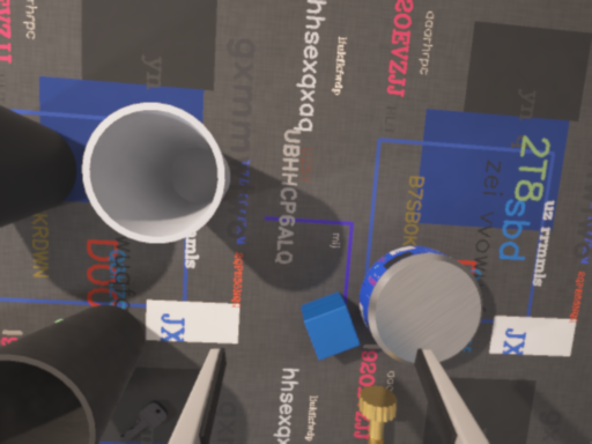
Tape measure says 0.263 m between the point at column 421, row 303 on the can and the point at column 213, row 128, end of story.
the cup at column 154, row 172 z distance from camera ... 0.308 m.
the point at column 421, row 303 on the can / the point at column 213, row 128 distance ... 0.263 m.
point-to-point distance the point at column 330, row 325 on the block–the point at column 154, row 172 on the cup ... 0.213 m.
